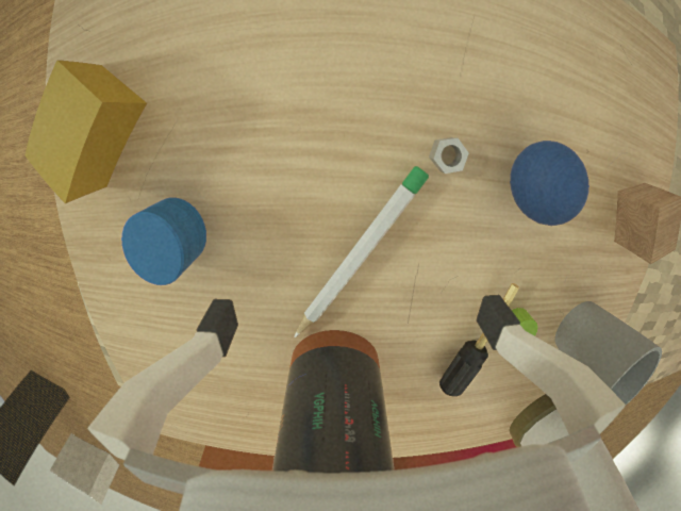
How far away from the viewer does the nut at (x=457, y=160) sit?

132 millimetres

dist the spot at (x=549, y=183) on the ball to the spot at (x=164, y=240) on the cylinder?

176 millimetres

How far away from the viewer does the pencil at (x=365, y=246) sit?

146 millimetres

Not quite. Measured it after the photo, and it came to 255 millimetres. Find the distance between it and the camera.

255 millimetres

